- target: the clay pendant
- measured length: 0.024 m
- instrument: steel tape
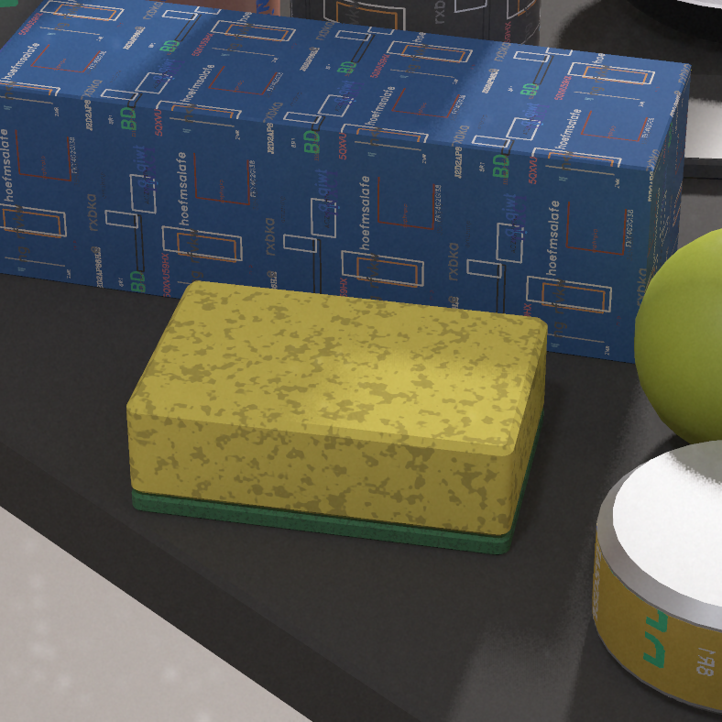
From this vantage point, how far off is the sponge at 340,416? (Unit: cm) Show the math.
Physical size ≈ 11.8 cm
Endpoints: (135, 389), (538, 438)
Size in the image = √((538 - 135)² + (438 - 389)²) = 406 px
Focal length ≈ 2560 px
Depth = focal length × physical size / size in the image = 2560 × 11.8 / 406 = 74.4 cm
